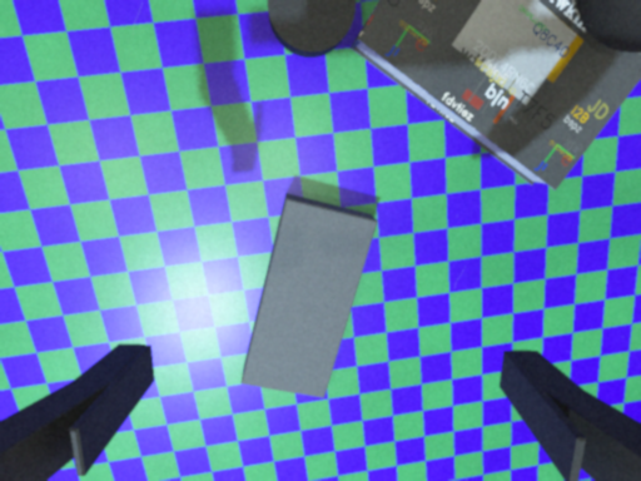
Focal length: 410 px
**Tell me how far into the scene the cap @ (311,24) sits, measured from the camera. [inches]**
about 7.5 in

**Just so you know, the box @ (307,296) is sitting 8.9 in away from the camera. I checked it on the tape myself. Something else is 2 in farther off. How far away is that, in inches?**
10.9 in

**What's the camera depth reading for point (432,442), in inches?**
about 11.3 in

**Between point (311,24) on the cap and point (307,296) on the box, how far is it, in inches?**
about 5.4 in

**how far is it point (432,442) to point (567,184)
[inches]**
about 7.6 in

